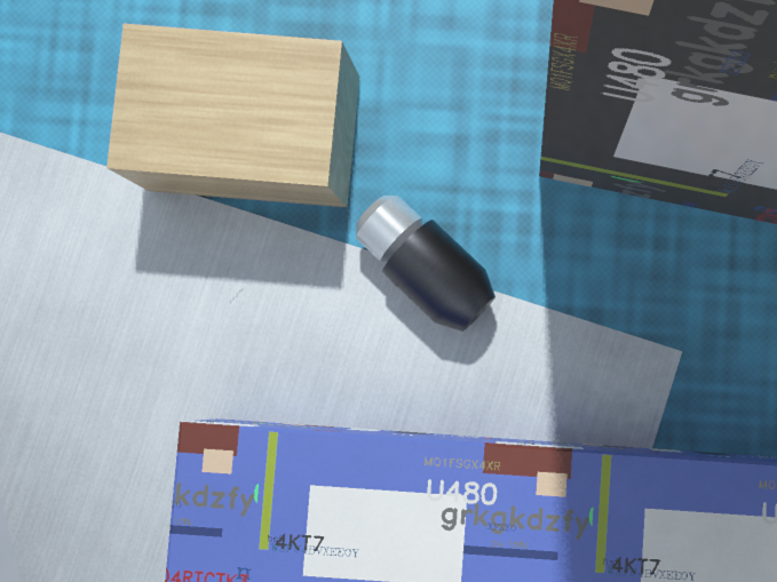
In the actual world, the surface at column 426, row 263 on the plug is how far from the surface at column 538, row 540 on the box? About 77 millimeters.
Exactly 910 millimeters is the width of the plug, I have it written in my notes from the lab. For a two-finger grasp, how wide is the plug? It looks closer to 19 millimeters, so I'd double-check that 910 millimeters.
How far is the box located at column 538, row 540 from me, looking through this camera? About 292 millimeters.
